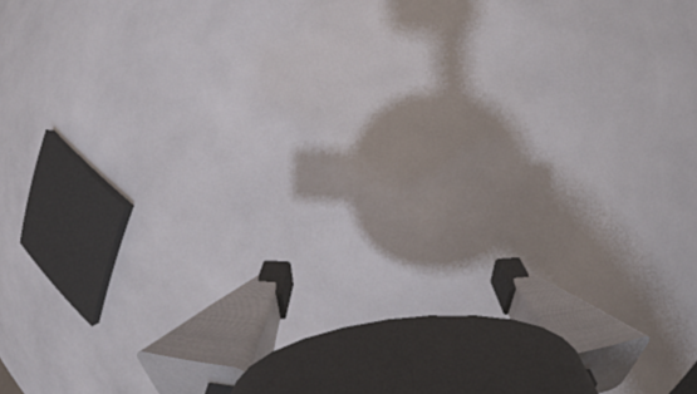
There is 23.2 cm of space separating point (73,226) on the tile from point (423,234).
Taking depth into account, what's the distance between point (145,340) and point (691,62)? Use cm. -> 39.3
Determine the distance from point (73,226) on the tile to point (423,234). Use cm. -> 23.2
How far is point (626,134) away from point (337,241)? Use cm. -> 16.4
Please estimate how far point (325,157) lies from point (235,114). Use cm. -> 5.6
